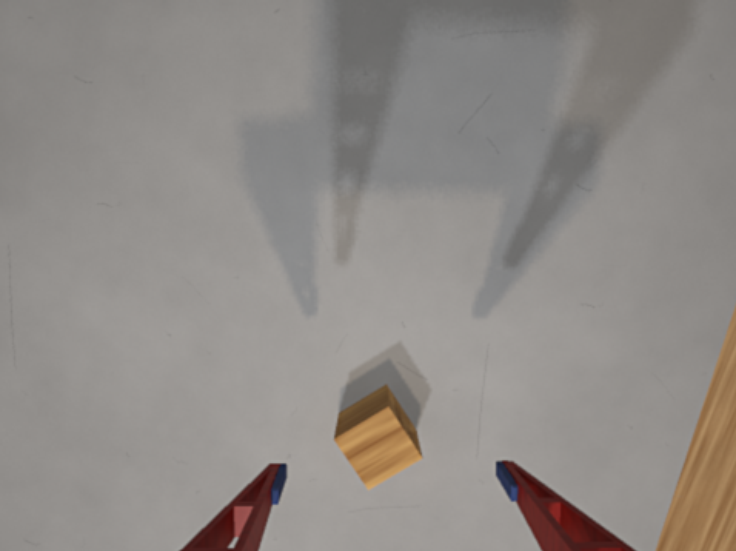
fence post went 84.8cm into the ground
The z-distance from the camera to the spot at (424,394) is 23cm.
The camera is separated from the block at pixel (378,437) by 20.2cm.
